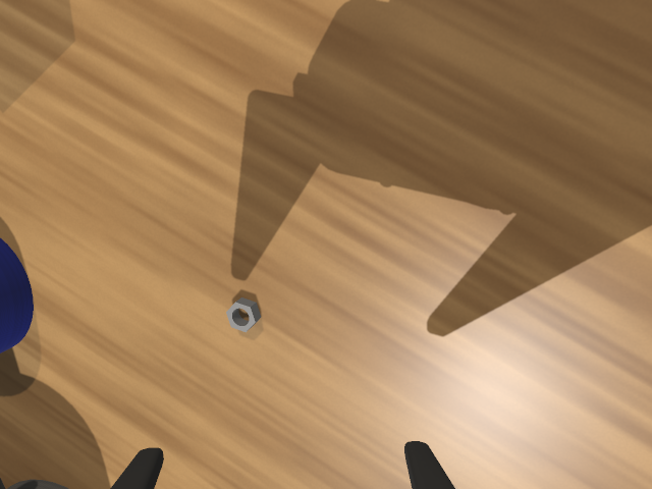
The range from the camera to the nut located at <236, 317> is 19.7 cm.
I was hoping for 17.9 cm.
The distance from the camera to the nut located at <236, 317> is 19.7 cm.
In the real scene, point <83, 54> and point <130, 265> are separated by 7.4 cm, point to point.
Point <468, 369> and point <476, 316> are 1.8 cm apart.
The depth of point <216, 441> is 21.7 cm.
